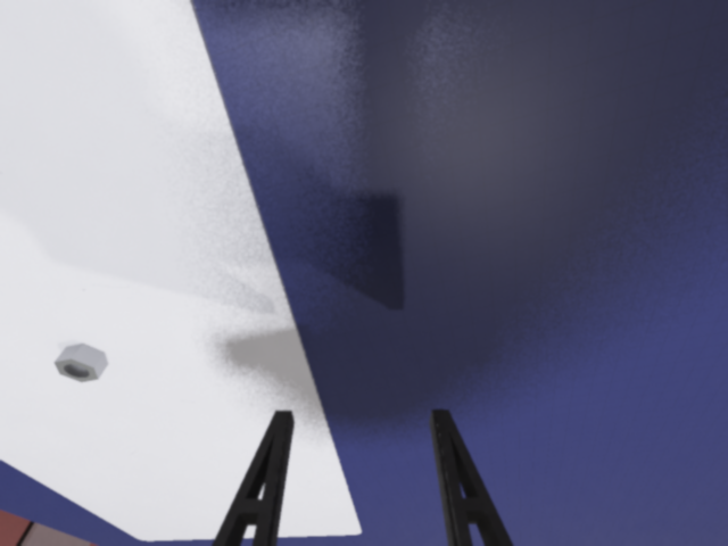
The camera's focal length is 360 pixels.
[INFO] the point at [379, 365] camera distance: 17.3 centimeters.
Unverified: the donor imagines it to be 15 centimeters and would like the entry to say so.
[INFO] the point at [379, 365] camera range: 17.3 centimeters.
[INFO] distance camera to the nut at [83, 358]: 15.5 centimeters.
